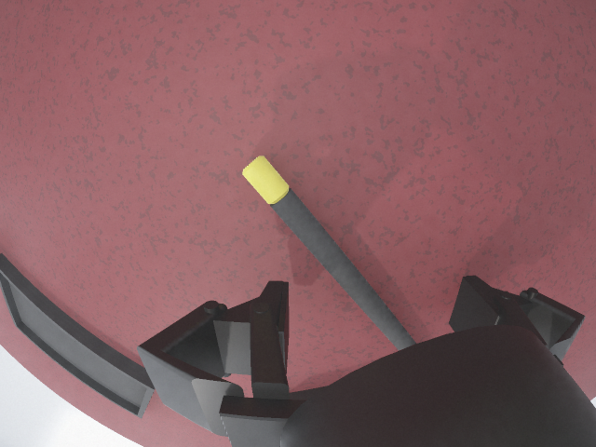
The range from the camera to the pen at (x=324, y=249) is 0.09 m.
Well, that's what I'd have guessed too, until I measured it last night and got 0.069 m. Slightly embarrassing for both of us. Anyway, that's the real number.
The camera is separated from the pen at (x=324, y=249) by 0.069 m.
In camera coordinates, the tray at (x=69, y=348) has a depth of 0.134 m.
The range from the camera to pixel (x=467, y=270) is 0.075 m.
